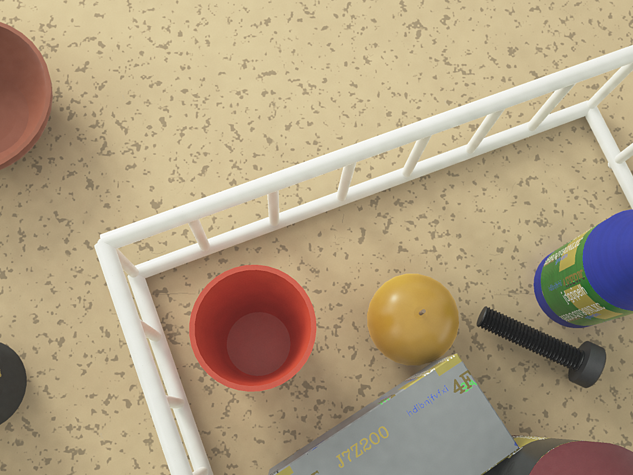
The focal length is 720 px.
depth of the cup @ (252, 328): 49.5 centimetres
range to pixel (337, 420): 48.6 centimetres
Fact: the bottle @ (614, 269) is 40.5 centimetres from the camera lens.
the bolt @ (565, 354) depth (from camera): 48.3 centimetres
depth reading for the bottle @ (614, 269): 40.5 centimetres
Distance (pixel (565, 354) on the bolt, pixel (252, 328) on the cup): 21.4 centimetres
